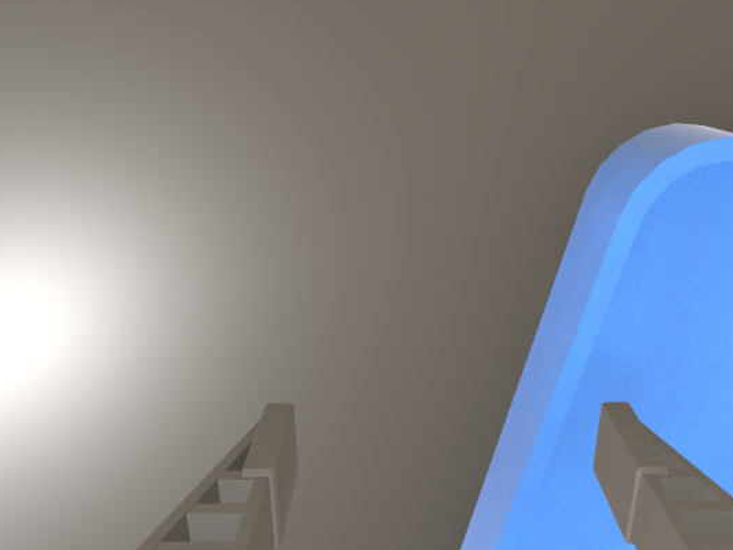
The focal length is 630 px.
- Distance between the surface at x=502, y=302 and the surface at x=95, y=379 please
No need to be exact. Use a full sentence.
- Between the surface at x=502, y=302 and the surface at x=95, y=379, the distance is 10 cm.
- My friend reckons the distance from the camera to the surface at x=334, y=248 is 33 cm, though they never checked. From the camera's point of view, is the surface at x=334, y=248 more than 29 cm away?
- No
